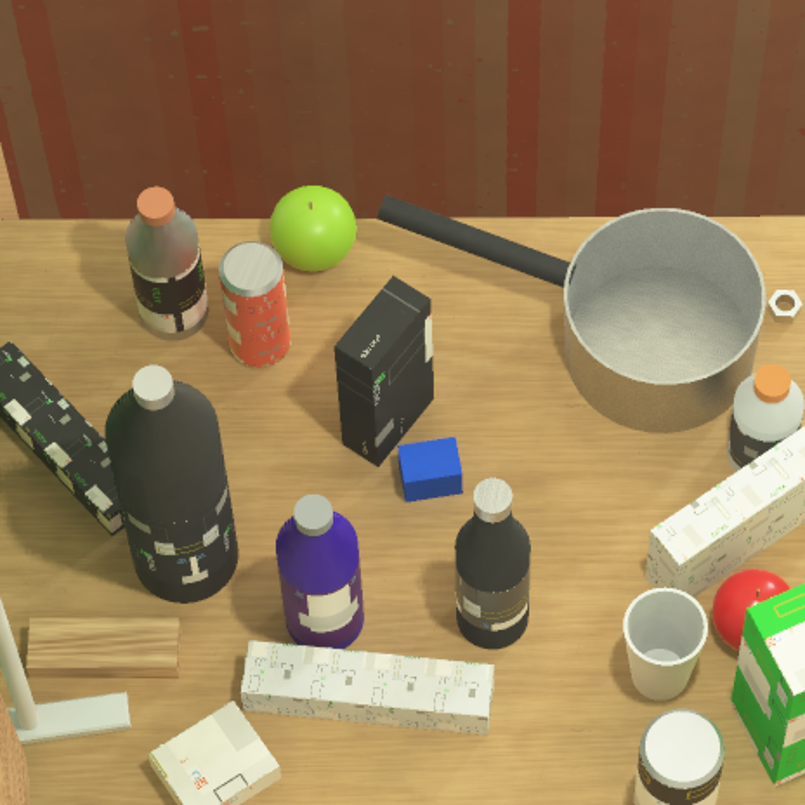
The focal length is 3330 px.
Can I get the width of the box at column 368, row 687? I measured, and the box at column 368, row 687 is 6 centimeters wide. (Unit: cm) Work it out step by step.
Real span ≈ 6.0 cm (given)
There's nothing to calculate: the width is 6.0 cm.
